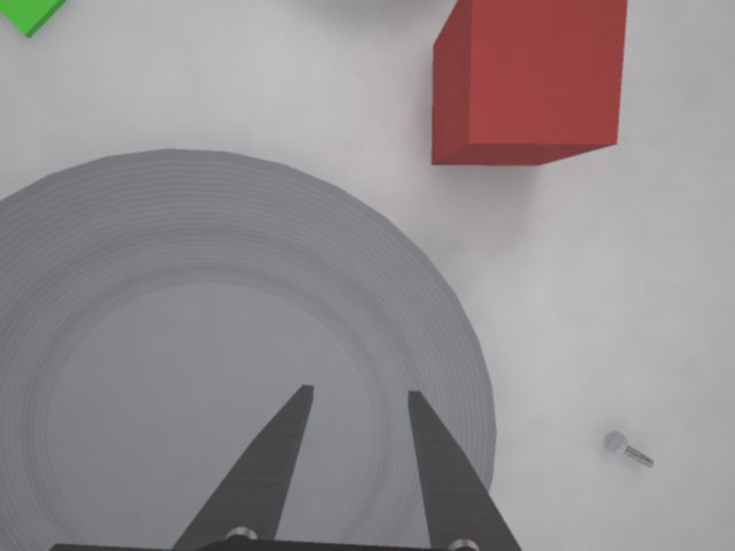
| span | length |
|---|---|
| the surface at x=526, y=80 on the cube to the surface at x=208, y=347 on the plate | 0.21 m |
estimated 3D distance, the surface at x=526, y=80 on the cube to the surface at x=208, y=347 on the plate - 0.21 m
